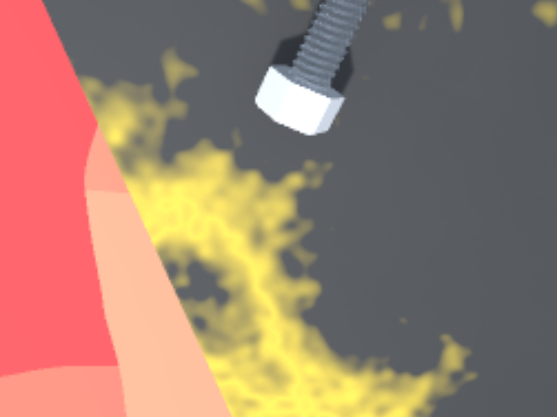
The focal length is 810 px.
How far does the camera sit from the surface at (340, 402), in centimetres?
27 cm

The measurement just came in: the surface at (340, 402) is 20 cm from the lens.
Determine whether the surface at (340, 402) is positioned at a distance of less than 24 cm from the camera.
yes

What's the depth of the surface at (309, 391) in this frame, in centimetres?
20 cm

